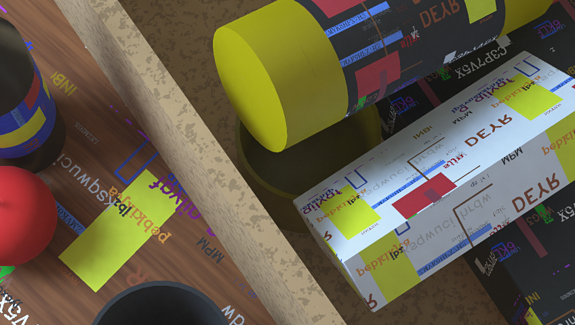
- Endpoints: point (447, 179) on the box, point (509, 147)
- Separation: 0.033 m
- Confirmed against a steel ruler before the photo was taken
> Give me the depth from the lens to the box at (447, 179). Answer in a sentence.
Relative to the camera, the box at (447, 179) sits at a depth of 0.596 m.
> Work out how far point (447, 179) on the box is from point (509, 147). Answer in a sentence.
Between point (447, 179) on the box and point (509, 147), the distance is 0.033 m.
